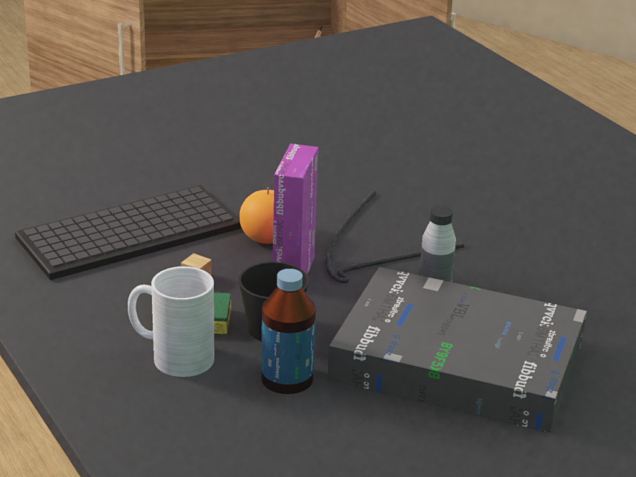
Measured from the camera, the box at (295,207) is 1.84 meters away.
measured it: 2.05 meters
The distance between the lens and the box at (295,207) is 2.05 meters.
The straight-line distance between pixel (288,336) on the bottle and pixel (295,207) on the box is 0.27 meters.
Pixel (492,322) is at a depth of 1.96 meters.
